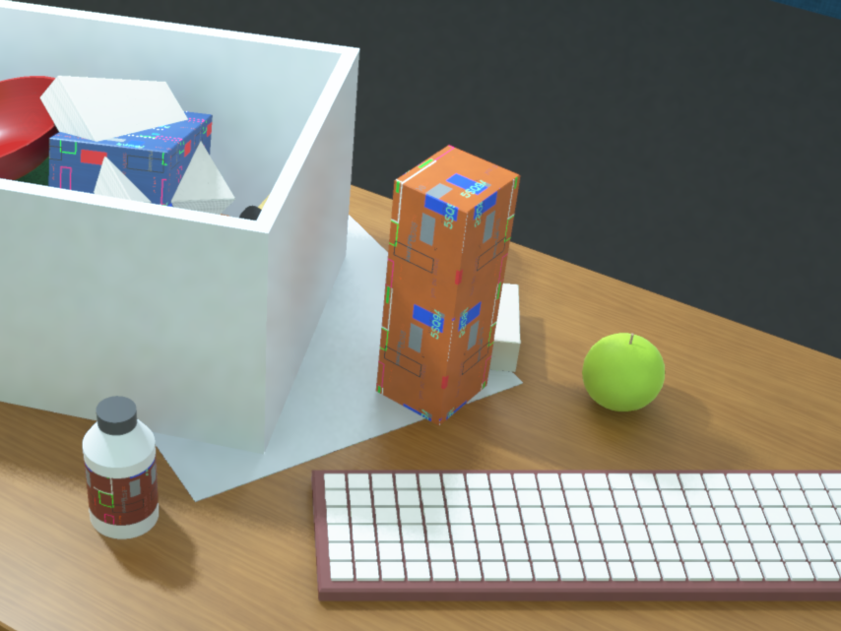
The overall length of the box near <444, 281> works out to 22.7 centimeters.
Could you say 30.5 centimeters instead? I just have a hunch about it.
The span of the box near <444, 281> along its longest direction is 22.7 centimeters.
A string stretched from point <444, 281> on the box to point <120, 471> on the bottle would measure 29.4 centimeters.
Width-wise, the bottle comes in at 5.3 centimeters.
